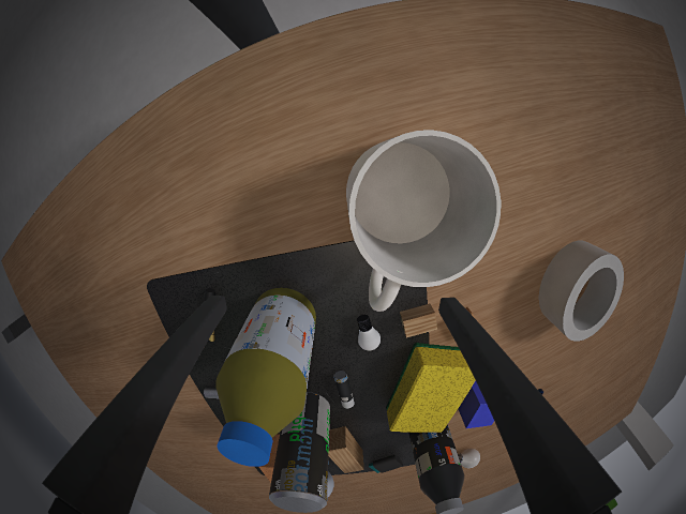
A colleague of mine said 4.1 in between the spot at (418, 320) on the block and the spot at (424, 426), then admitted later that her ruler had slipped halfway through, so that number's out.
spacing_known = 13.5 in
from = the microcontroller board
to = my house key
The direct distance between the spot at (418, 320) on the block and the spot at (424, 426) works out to 5.5 in.
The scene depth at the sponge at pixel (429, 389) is 10 in.
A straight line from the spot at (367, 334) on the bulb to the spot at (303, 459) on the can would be 5.3 in long.
